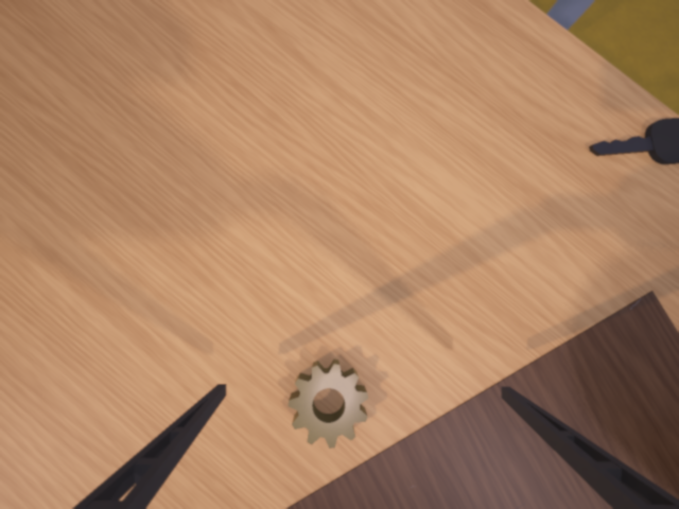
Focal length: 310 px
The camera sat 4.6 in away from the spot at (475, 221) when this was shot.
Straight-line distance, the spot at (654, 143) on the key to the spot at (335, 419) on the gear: 6.3 in.
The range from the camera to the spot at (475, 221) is 4.6 in.
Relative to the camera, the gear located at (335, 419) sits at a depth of 4 in.
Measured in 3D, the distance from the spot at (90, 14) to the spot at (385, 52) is 4.6 in.
